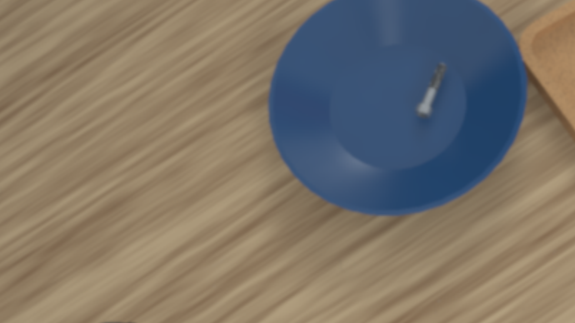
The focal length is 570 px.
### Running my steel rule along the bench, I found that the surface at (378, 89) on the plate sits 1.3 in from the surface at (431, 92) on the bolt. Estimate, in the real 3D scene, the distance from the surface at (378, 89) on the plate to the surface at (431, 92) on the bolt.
1.3 in

